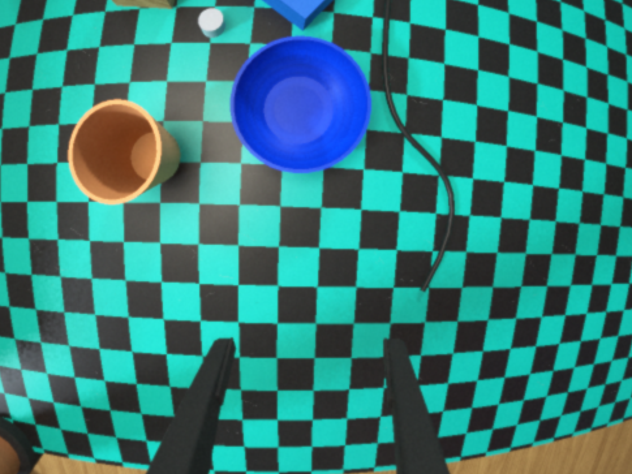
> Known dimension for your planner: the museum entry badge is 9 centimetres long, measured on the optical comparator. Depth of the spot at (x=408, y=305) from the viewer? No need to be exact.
39 centimetres
